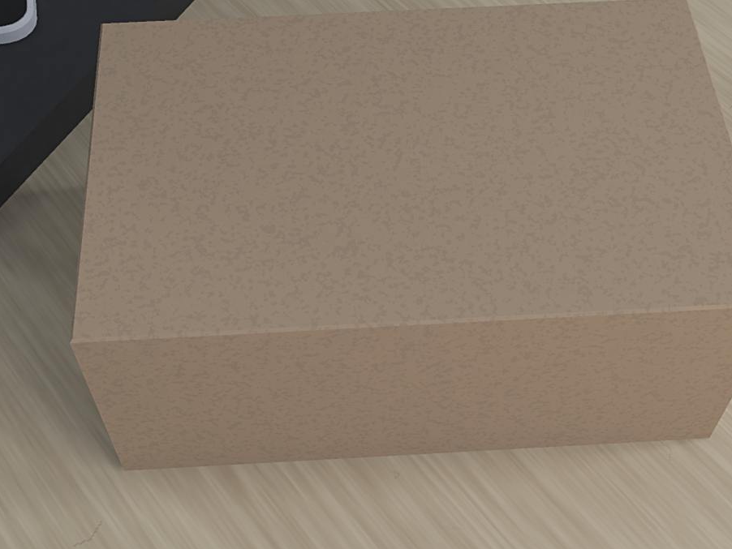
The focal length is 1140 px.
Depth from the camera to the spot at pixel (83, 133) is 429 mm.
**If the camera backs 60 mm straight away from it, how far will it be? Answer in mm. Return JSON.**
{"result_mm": 489}

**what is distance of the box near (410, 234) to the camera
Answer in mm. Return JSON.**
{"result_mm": 305}

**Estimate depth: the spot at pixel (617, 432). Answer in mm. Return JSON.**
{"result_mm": 350}

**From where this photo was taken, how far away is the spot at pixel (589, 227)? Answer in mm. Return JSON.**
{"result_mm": 306}

